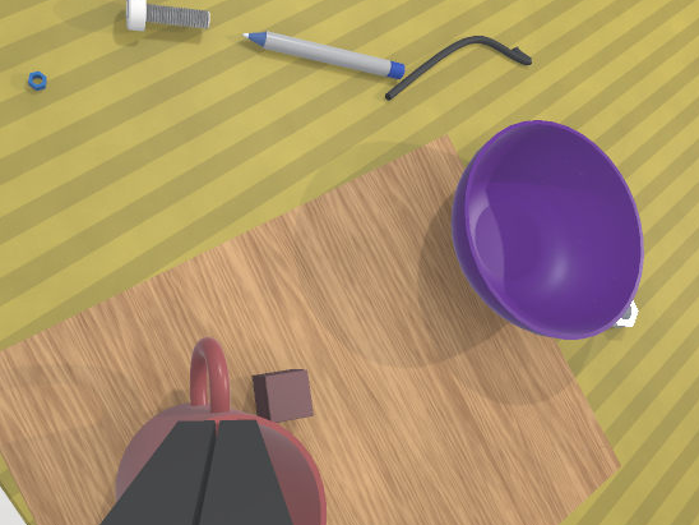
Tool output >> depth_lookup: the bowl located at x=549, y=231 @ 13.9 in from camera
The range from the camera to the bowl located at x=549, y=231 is 13.9 in.
